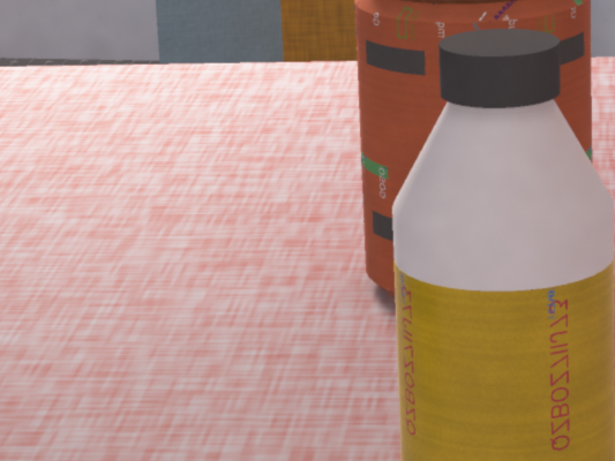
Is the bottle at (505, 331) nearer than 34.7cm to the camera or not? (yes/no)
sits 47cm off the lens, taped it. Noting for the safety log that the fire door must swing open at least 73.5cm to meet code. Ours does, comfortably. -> no
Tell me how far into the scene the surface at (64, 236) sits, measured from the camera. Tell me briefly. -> It's 73.3cm away.
